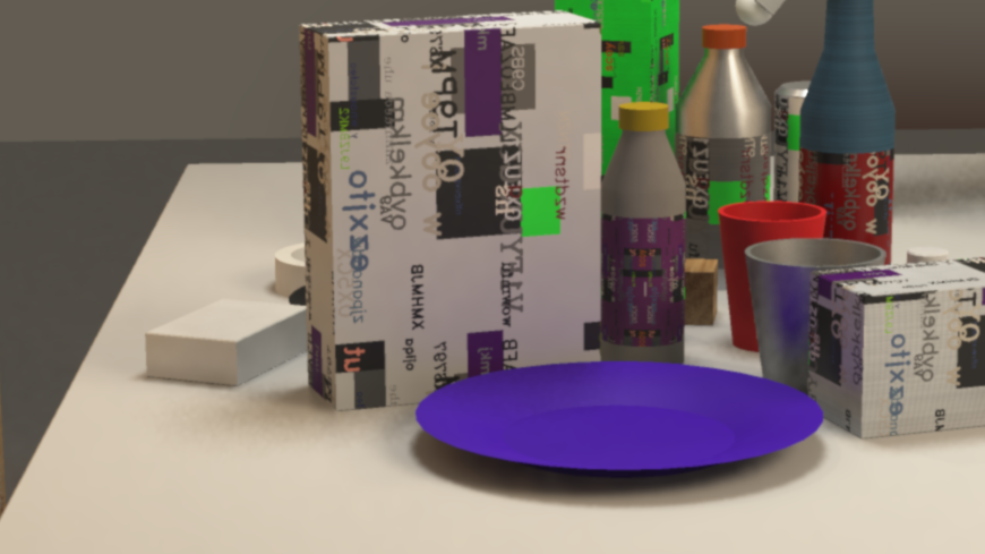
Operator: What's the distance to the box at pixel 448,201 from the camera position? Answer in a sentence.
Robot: I'd say 4.9 ft.
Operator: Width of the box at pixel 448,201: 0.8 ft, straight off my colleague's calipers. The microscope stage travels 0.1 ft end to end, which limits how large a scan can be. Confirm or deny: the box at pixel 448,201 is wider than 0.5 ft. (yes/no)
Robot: yes
